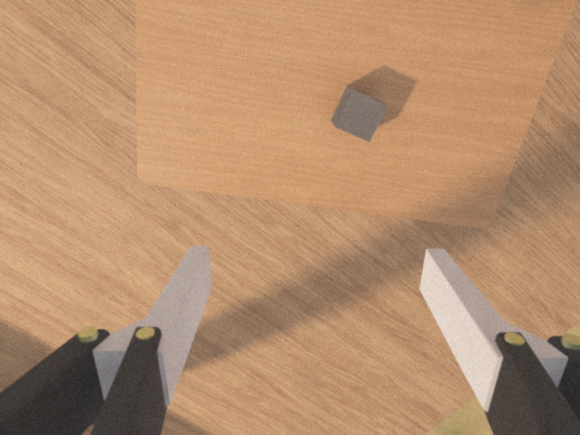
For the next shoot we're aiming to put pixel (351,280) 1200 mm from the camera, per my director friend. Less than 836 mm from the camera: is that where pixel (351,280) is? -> yes
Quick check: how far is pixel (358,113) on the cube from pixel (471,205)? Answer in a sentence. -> It's about 160 mm.
